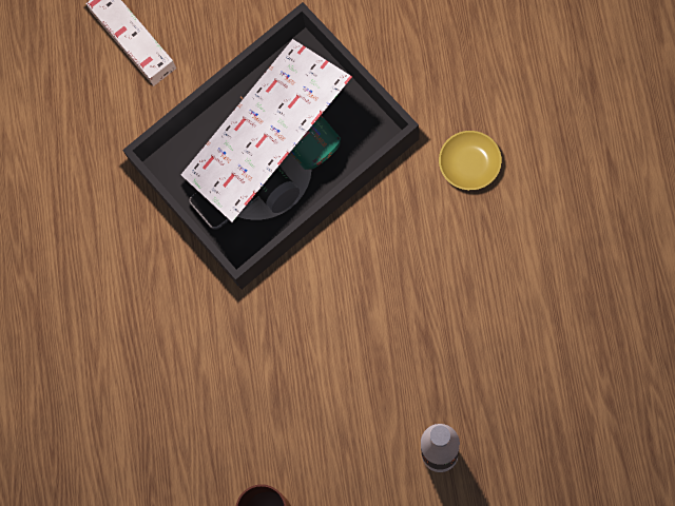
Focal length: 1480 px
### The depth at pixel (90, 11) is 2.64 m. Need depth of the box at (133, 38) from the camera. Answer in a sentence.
The camera is separated from the box at (133, 38) by 2.58 m.

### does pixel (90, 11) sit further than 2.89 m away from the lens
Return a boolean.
false

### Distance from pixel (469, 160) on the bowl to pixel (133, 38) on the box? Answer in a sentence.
As the crow flies, pixel (133, 38) on the box to pixel (469, 160) on the bowl is 0.62 m.

